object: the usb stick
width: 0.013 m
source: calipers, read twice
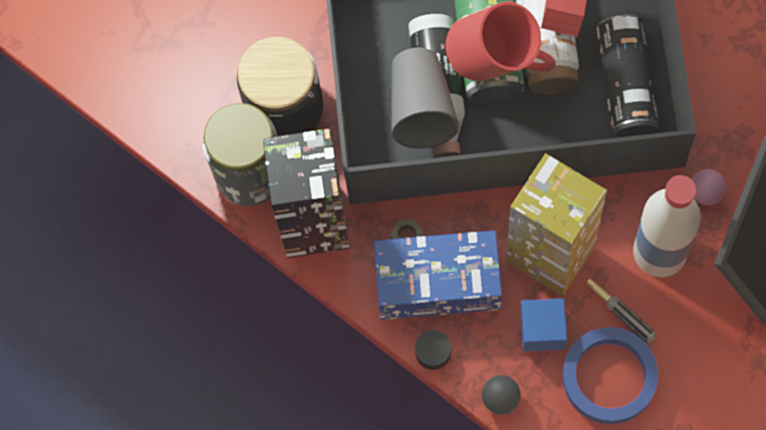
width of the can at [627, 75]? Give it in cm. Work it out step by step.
Depth: about 232.8 cm
Edges: (605, 78), (649, 71)
Size in pixels = sqrt((649 - 605)^2 + (78 - 71)^2) = 45 px
Focal length: about 2080 px
Actual size = depth * size in pixels / focal length = 232.8 * 45 / 2080 = 5.0 cm
